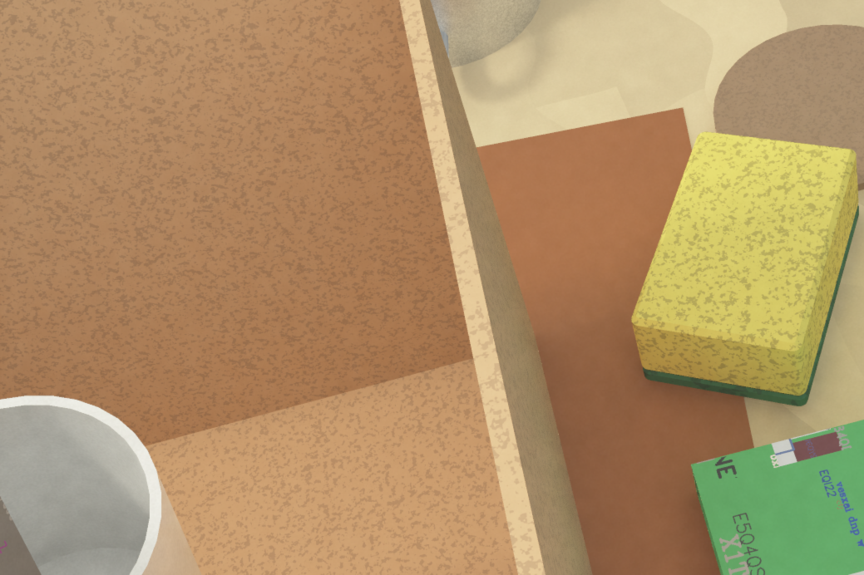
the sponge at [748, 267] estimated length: 9.9 centimeters
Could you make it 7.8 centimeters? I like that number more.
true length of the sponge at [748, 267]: 9.9 centimeters
